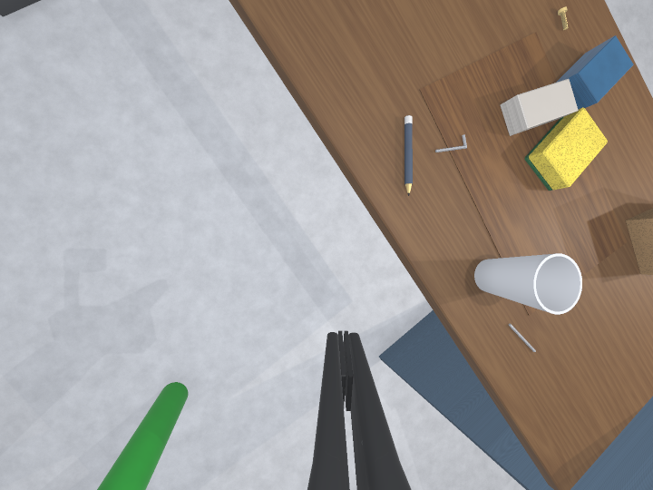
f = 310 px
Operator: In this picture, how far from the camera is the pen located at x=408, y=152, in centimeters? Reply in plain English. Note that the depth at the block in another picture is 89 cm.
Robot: Maybe 40.1 cm.
